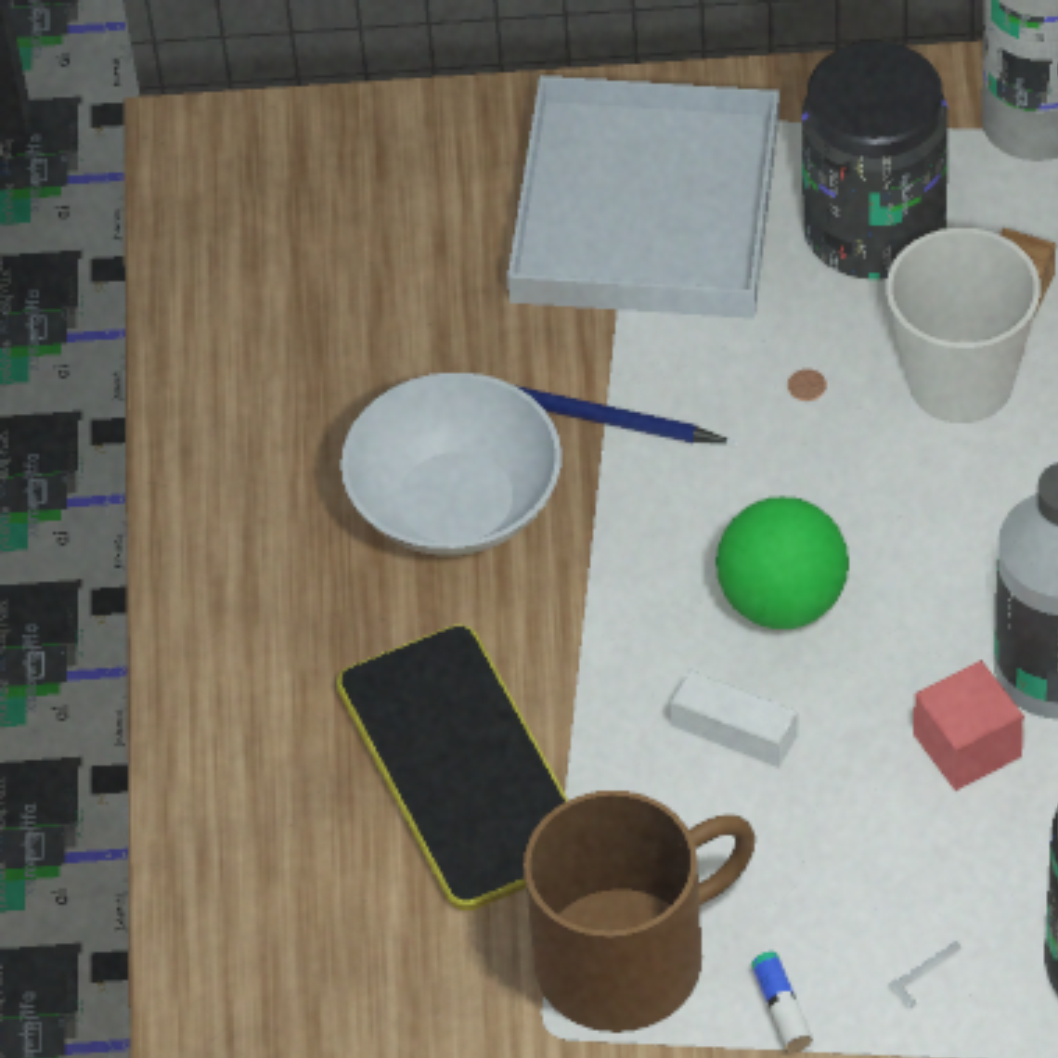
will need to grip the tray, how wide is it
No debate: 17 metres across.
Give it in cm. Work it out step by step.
17 metres can't be right, so I'll go by the picture.
Distance ≈ 266.7 cm
Opposite edges: (522, 188), (766, 204)
Span in the image = √((766 − 522)² + (204 − 188)²) = 245 px
Focal length ≈ 4980 px
True span = distance × span in the image / focal length = 266.7 × 245 / 4980 = 13.1 cm
